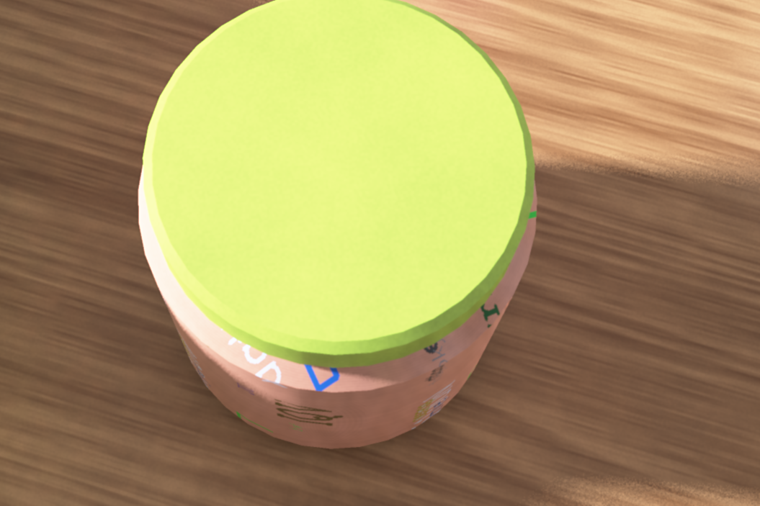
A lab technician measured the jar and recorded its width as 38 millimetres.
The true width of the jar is 38 millimetres.
